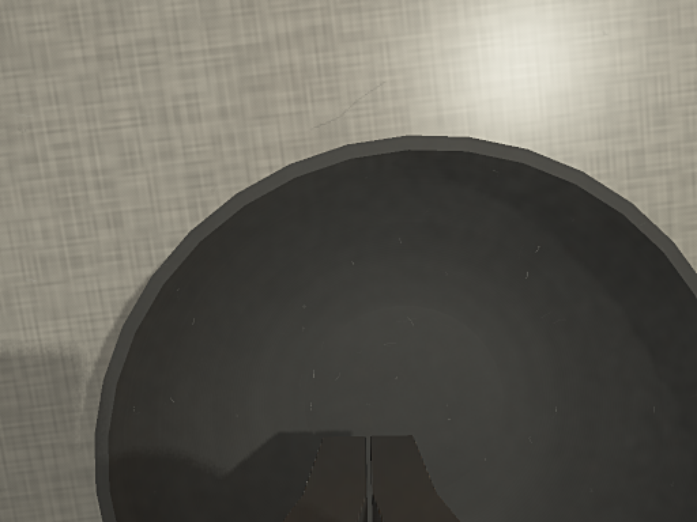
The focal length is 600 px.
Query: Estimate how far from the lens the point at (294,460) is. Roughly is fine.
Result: That's 17 centimetres.
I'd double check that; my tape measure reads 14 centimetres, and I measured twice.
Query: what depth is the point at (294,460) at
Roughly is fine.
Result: According to the information above, 14 centimetres.
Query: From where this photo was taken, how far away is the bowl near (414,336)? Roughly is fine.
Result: 14 centimetres from the camera.
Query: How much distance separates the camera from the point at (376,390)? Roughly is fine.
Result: 14 centimetres from the camera.
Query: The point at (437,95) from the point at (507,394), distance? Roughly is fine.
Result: I get 7 centimetres.
